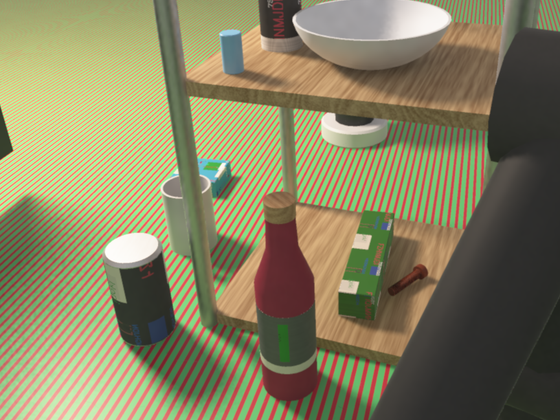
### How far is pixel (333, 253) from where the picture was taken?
The depth is 87.5cm.

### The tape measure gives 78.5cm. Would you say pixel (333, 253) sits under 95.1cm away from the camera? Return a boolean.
true

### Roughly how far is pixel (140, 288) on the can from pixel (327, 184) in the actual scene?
I get 39.4cm.

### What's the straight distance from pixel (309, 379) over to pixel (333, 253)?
21cm

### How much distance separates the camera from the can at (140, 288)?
Depth: 64.4cm.

